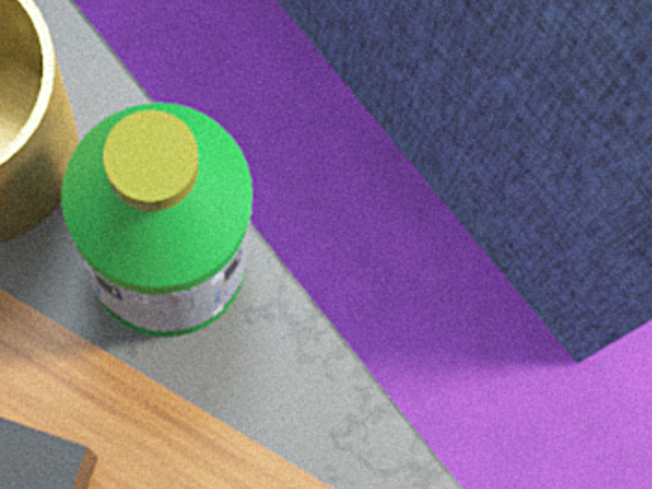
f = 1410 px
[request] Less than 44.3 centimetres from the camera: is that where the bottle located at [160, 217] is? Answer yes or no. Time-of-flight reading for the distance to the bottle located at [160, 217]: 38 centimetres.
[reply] yes
